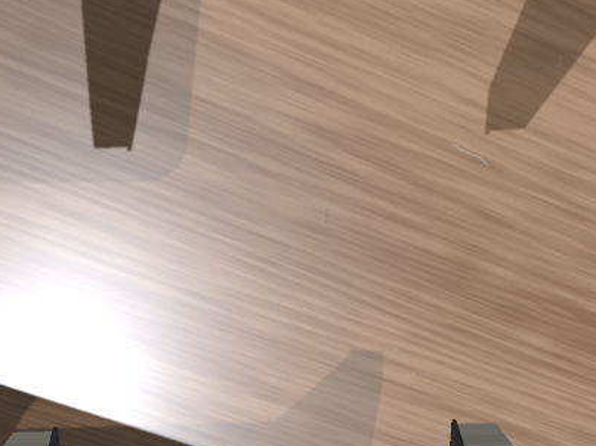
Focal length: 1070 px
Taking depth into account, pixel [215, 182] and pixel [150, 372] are 4 cm apart.
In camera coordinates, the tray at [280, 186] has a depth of 17 cm.
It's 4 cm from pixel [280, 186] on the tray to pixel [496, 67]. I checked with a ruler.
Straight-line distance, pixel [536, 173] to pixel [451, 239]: 2 cm.
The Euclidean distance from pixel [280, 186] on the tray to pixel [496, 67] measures 4 cm.
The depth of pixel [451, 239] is 19 cm.
